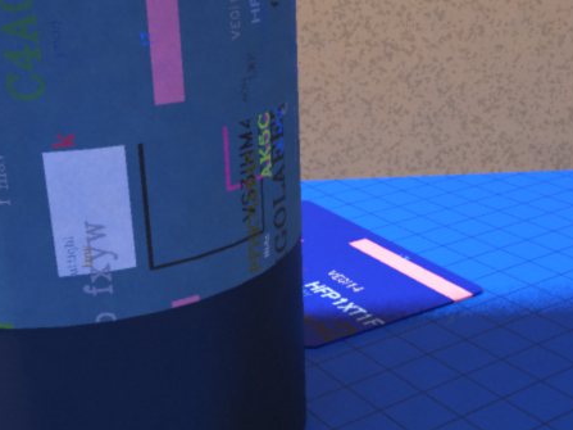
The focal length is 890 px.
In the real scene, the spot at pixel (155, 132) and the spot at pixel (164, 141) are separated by 0.2 cm, point to point.
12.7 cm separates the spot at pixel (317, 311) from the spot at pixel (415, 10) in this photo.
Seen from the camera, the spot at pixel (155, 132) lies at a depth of 12.1 cm.
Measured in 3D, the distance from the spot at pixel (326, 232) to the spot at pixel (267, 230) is 12.5 cm.
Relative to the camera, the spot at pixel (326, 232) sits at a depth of 26.4 cm.
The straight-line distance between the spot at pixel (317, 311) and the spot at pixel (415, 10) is 12.7 cm.
